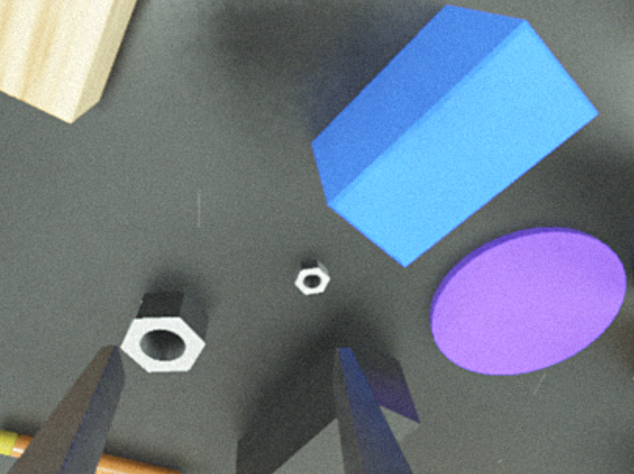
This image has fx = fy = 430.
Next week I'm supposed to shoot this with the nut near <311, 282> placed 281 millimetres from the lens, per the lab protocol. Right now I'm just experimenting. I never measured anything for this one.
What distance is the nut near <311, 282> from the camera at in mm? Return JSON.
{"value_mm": 194}
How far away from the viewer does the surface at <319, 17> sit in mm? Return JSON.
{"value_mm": 136}
